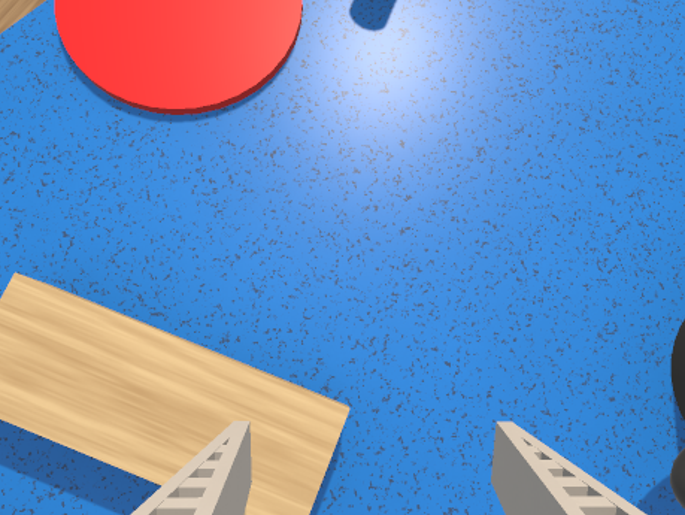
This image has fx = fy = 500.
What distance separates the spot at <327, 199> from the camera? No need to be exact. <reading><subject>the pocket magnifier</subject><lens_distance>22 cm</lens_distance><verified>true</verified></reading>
18 cm.
